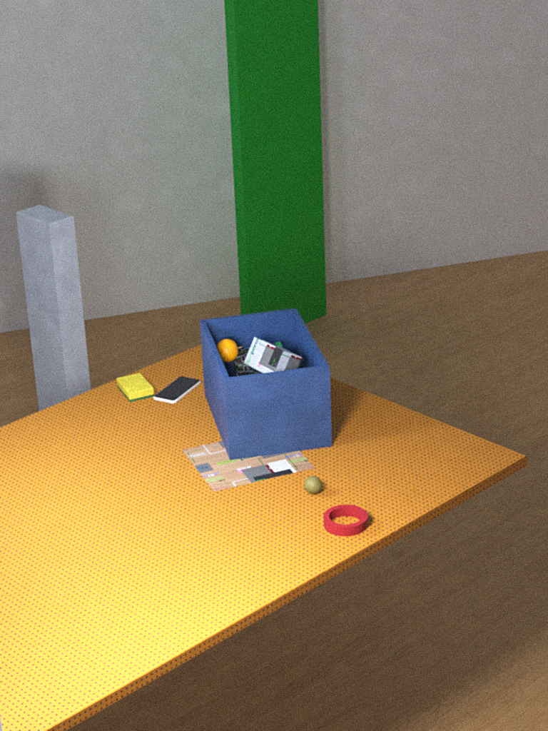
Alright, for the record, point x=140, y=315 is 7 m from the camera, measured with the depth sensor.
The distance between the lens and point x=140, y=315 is 7 m.
